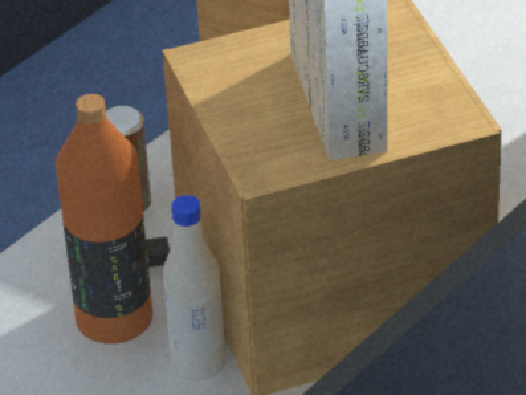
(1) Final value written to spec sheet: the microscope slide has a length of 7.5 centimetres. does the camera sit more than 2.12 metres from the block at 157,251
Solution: Yes.
